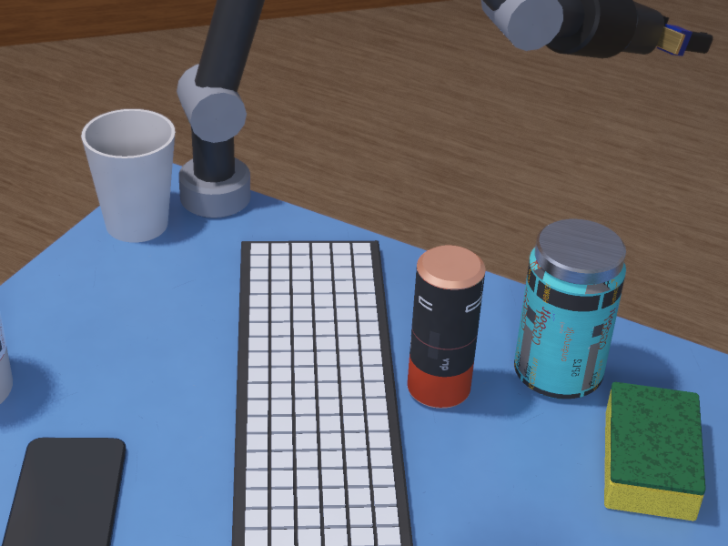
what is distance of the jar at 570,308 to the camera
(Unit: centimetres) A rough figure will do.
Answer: 97
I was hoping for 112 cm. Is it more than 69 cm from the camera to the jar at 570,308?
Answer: yes
